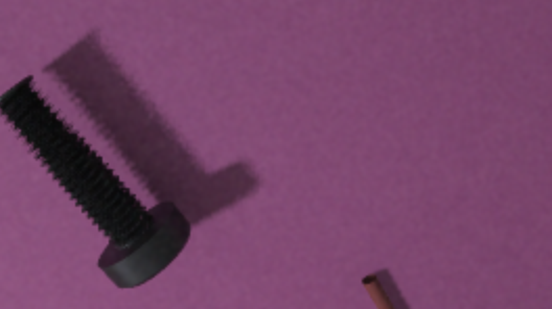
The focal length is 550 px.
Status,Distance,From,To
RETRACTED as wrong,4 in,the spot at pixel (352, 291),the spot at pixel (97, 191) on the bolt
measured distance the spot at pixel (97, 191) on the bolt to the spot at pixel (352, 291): 5 in
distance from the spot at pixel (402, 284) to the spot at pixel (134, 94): 6 in
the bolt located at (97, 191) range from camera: 8 in
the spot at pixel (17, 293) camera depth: 10 in
